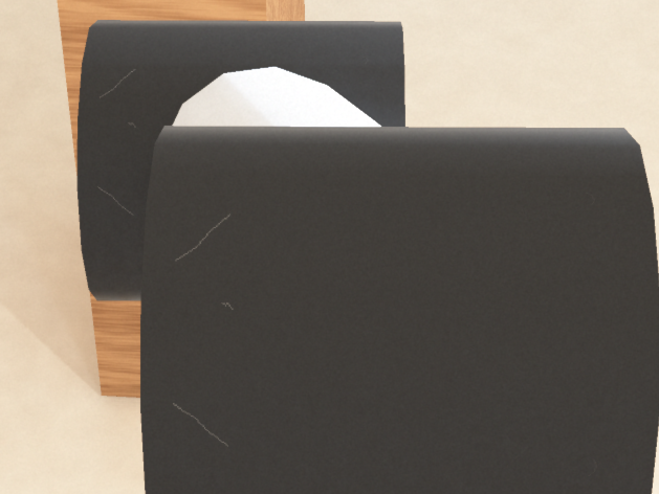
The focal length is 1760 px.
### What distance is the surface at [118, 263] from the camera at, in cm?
45.4 cm

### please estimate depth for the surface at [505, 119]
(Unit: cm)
284.5 cm

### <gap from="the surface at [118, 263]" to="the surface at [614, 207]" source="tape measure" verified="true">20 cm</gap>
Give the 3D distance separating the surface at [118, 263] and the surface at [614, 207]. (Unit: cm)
20 cm

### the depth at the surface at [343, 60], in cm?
45.8 cm

